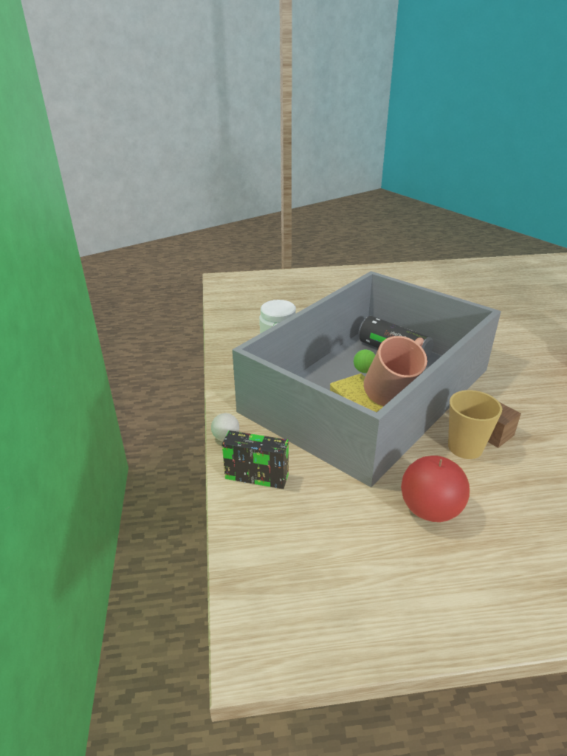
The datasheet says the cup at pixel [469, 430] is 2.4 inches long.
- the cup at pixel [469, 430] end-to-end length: 2.4 inches
